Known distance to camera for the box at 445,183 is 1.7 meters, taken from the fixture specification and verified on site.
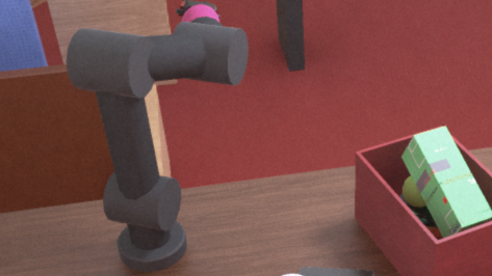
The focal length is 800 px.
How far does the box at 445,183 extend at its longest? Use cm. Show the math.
Depth ~ 170.0 cm (as stated)
Endpoints: (420, 134), (469, 228)
Size in pixels = sqrt((469 - 420)**2 + (228 - 134)**2) = 106 px
Real size = depth * size in pixels / focal length = 170.0 * 106 / 800 = 22.5 cm
